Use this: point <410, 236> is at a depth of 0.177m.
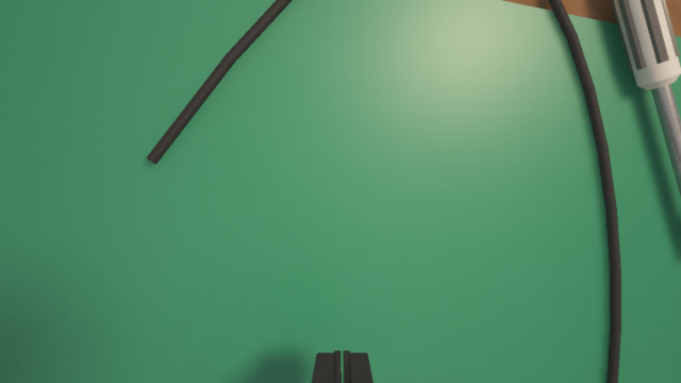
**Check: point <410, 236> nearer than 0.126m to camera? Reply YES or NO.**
NO

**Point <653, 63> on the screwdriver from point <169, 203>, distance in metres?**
0.204m

